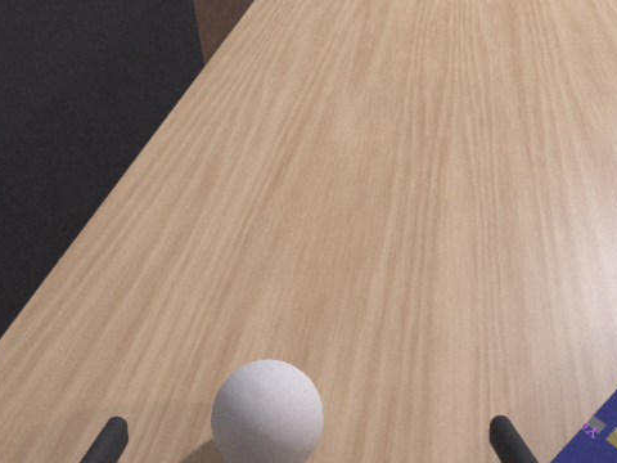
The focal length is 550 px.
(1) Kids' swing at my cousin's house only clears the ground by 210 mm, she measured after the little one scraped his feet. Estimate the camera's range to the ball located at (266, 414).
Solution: 178 mm
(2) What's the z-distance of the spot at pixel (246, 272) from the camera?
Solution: 277 mm
